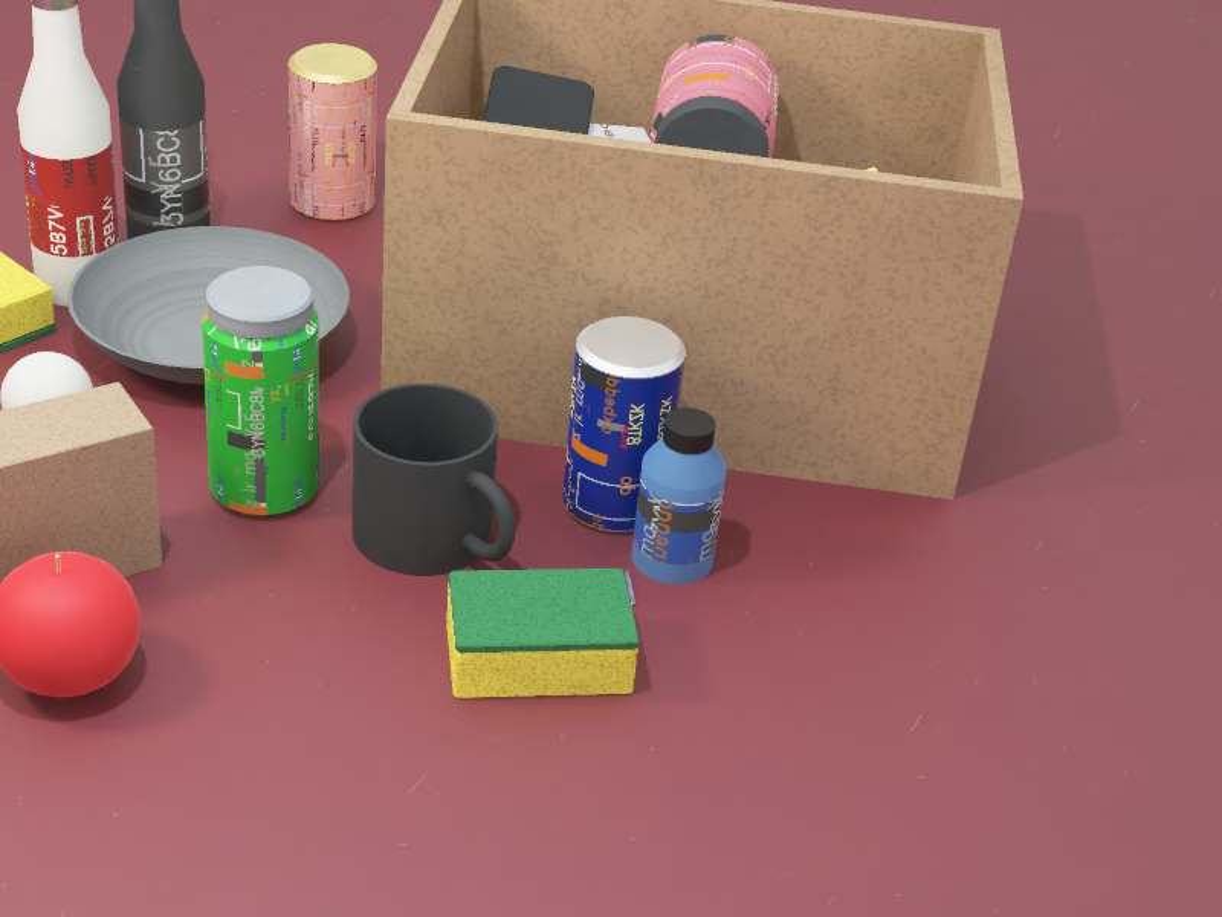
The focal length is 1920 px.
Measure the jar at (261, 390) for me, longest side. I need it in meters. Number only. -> 0.152
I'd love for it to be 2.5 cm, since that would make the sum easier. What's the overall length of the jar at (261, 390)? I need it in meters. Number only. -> 0.152
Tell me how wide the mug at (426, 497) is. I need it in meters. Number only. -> 0.086
